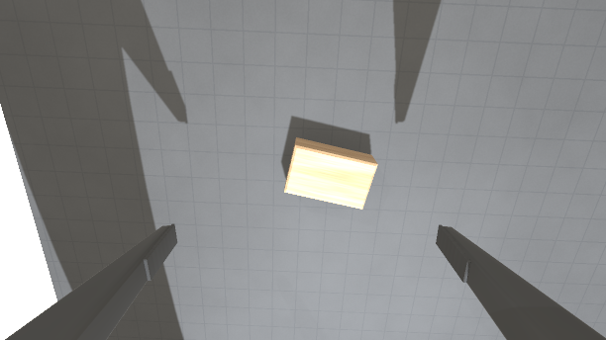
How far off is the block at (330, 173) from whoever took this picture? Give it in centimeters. The block at (330, 173) sits 16 cm from the camera.
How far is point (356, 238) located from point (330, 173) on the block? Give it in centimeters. From point (330, 173) on the block to point (356, 238) it is 5.7 cm.
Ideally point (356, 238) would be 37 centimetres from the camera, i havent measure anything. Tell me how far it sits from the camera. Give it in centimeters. Relative to the camera, point (356, 238) sits at a depth of 19.3 cm.
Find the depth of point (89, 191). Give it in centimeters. Point (89, 191) is at a depth of 18.4 cm.
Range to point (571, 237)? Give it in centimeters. Point (571, 237) is at a depth of 19.2 cm.
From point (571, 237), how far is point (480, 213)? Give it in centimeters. Straight-line distance, point (571, 237) to point (480, 213): 6.1 cm.
